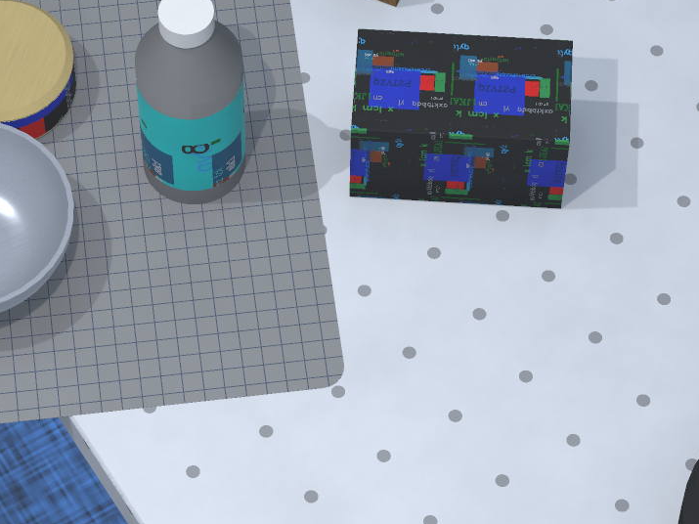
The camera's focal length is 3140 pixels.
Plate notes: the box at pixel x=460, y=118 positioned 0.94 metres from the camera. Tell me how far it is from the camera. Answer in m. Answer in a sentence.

The box at pixel x=460, y=118 is at a depth of 0.94 metres.

